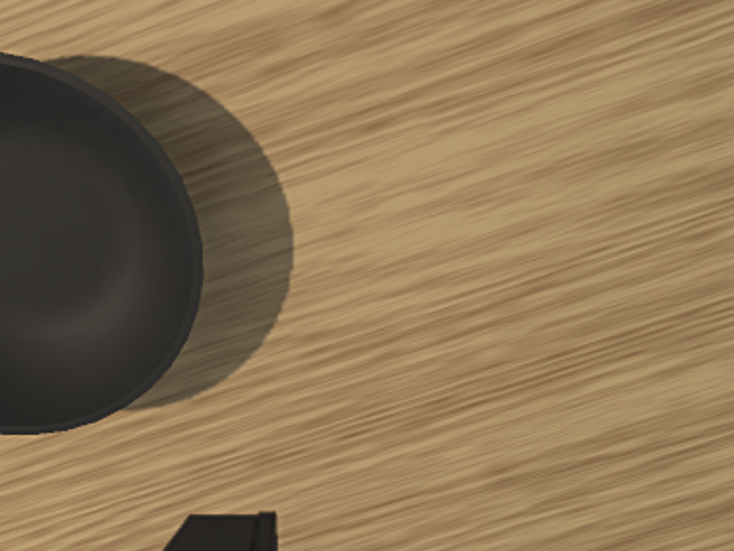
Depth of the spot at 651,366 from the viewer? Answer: 297 millimeters
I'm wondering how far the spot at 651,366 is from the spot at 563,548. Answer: 77 millimeters
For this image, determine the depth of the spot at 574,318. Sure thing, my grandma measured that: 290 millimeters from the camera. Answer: 290 millimeters
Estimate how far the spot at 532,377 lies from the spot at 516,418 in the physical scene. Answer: 16 millimeters
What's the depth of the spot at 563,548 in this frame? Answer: 325 millimeters
